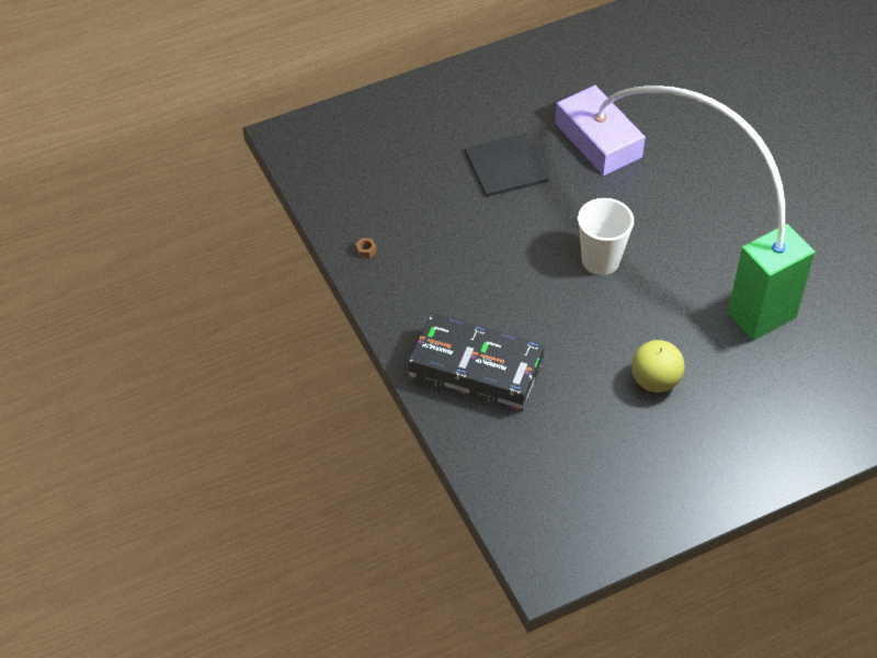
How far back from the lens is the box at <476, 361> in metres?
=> 2.2 meters.
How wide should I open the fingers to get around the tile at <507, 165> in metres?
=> 0.1 meters.
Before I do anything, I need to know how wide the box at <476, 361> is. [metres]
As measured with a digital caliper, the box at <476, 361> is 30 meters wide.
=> About 0.1 meters, going by the photo. Is 30 meters a typo?
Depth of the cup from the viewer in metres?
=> 2.3 meters.
